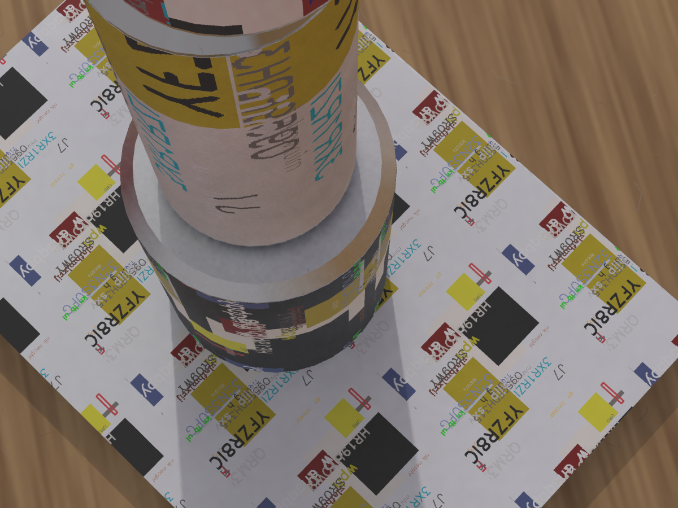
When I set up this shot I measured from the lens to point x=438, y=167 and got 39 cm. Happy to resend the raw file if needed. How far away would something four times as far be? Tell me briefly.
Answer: That would be 156 cm.
